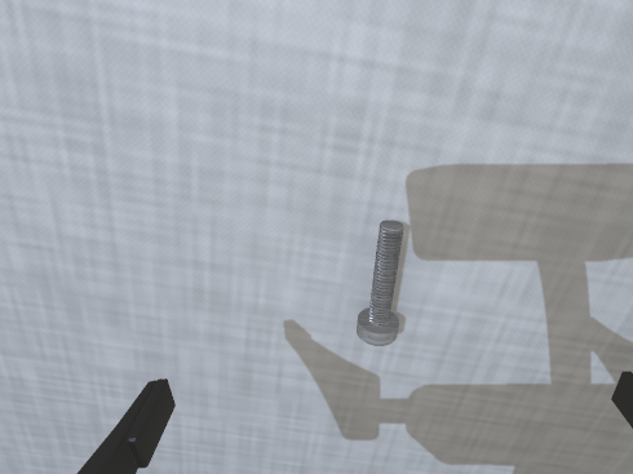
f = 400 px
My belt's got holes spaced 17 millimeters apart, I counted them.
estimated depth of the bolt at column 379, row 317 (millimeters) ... 139
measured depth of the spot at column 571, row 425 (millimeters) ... 170
